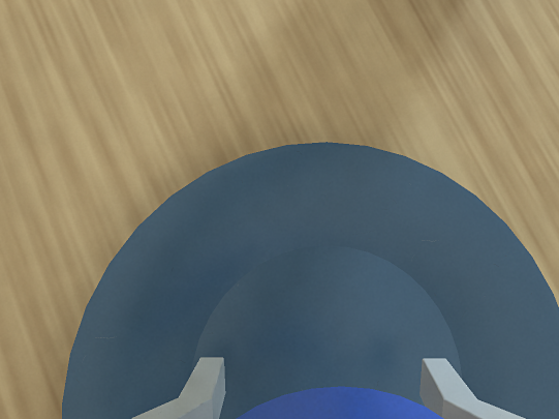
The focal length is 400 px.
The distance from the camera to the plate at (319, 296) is 7 inches.
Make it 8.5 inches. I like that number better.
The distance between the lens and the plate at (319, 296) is 7 inches.
